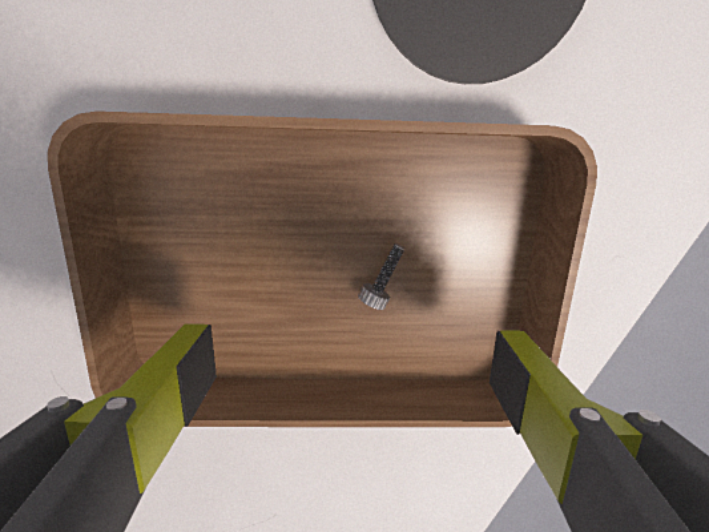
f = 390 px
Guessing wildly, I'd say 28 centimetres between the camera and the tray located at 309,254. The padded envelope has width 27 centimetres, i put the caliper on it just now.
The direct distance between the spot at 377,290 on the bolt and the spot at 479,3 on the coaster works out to 13 centimetres.
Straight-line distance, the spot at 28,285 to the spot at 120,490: 15 centimetres.
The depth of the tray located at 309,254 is 19 centimetres.
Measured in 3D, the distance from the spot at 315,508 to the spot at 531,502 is 161 centimetres.
